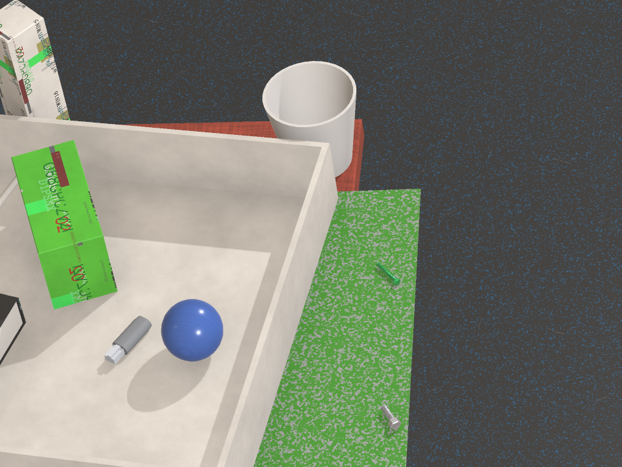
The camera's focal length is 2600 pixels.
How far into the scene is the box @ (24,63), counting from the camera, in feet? 8.2 feet
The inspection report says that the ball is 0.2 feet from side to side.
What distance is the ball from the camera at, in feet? 8.4 feet
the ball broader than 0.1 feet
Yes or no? yes
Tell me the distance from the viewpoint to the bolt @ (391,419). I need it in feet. 8.3 feet
